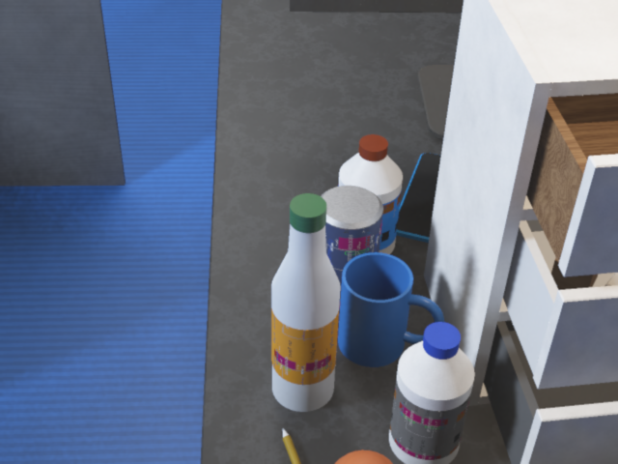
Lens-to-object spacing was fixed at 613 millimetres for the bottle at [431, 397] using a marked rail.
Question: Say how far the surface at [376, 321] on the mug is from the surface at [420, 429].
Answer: The straight-line distance between the surface at [376, 321] on the mug and the surface at [420, 429] is 95 millimetres.

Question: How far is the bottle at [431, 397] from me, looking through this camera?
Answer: The distance from the camera to the bottle at [431, 397] is 613 millimetres.

